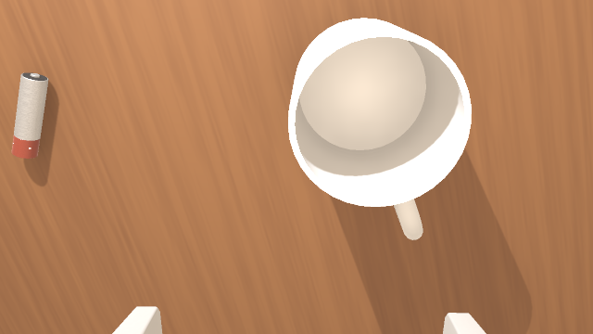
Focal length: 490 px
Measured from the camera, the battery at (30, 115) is 11.4 in away.
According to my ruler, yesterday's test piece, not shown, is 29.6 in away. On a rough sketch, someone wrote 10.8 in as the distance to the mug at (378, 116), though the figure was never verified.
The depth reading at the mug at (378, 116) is 11.5 in.
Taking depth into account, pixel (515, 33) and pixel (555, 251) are 5.8 in apart.
